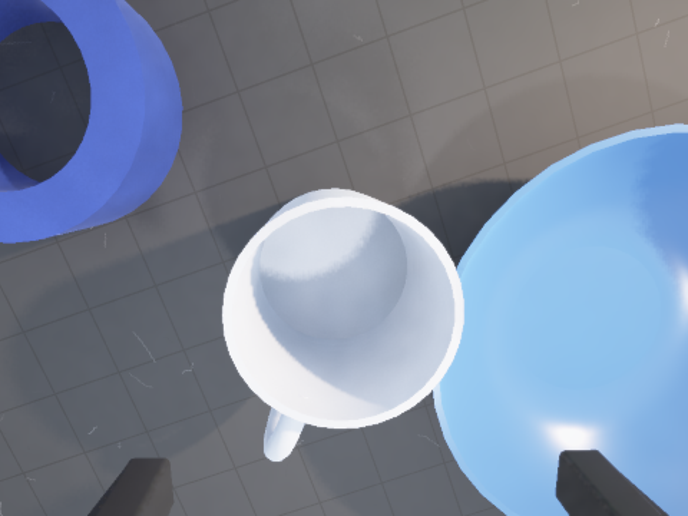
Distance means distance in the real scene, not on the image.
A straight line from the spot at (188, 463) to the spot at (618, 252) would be 256 mm long.
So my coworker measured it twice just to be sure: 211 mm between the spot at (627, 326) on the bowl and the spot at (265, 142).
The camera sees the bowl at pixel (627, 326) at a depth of 241 mm.
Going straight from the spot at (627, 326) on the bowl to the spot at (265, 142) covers 211 mm.
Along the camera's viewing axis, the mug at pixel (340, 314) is 229 mm out.
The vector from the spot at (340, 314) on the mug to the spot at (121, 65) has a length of 147 mm.
